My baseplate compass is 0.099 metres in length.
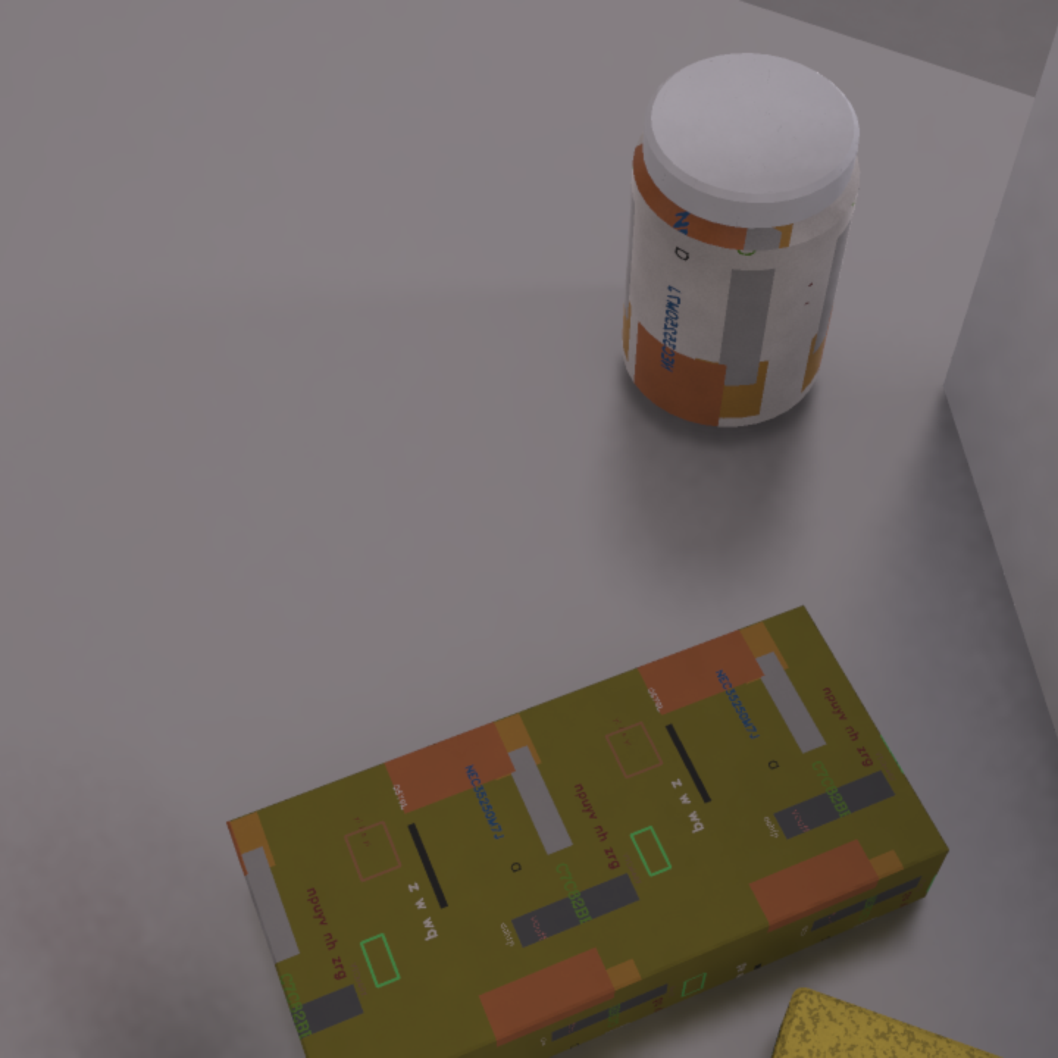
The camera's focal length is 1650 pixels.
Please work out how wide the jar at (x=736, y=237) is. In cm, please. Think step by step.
Distance ≈ 54.7 cm
Endpoints: (629, 216), (840, 262)
Size in the image = √((840 − 629)² + (262 − 216)²) = 216 px
True size = distance × size in the image / focal length = 54.7 × 216 / 1650 = 7.2 cm
